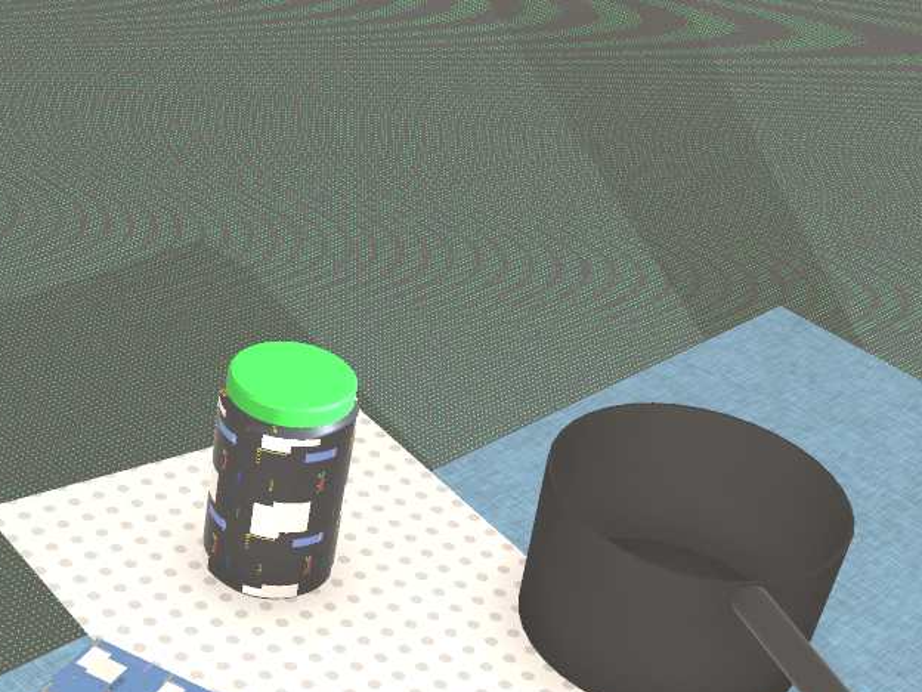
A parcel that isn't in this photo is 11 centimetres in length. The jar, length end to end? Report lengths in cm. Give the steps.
Depth ≈ 123.2 cm
Endpoints: (256, 595), (298, 343)
Size in the image = √((298 - 256)² + (595 - 343)²) = 255 px
Focal length ≈ 1910 px
Physical size = depth · size in the image / focal length = 123.2 · 255 / 1910 = 16.4 cm
